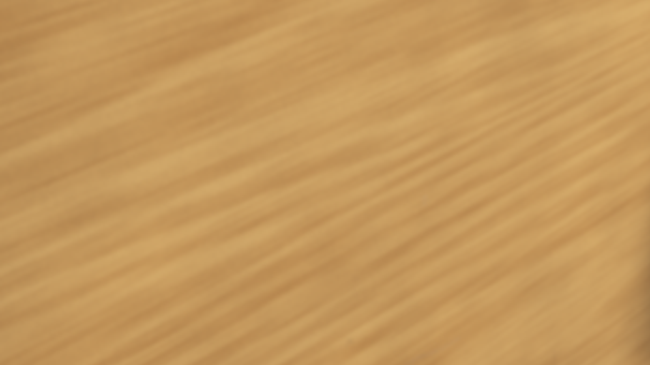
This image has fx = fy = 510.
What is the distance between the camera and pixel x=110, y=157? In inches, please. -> ~3.9 inches.
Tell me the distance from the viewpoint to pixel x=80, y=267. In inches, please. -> ~3.8 inches.
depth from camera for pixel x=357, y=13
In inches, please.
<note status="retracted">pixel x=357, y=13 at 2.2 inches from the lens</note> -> ~4.6 inches.
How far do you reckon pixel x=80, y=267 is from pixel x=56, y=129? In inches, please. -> ~1 inch.
